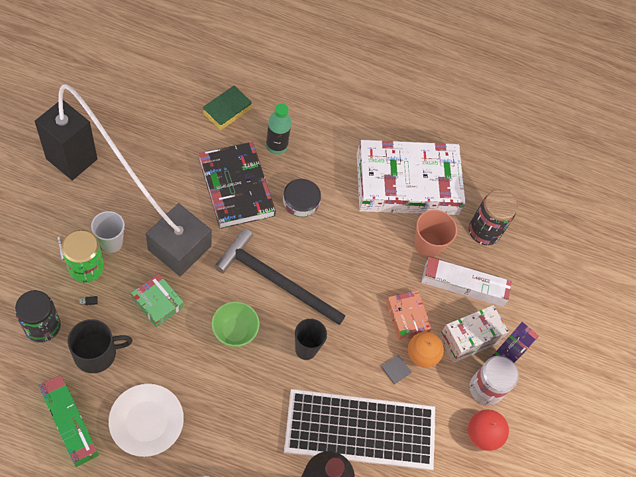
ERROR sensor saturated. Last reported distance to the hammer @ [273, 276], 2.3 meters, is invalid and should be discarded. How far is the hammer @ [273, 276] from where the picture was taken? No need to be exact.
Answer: 1.9 meters.
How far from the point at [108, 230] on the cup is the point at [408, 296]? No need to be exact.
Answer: 0.7 meters.
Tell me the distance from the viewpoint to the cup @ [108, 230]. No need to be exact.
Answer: 1.9 meters.
